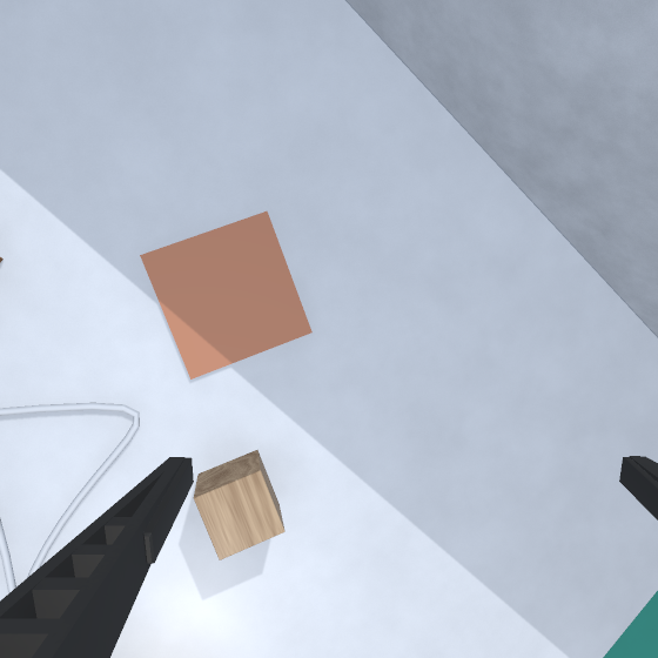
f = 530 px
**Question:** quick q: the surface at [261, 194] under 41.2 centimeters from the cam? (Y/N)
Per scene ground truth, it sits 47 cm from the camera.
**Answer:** N

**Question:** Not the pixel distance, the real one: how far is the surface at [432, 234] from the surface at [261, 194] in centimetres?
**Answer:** 16.4 centimeters

